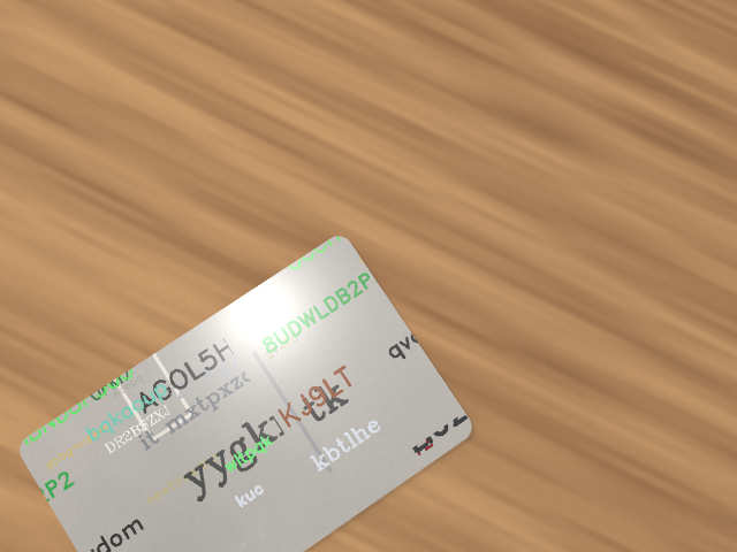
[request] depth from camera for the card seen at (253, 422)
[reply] The card seen at (253, 422) sits about 5.4 inches away.
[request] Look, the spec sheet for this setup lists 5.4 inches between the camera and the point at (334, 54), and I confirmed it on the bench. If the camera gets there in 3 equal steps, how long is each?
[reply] That would be 1.8 inches.
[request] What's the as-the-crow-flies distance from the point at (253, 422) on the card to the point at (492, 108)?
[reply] Straight line: 3.3 inches.
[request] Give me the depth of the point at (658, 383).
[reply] The camera is 5.1 inches from the point at (658, 383).
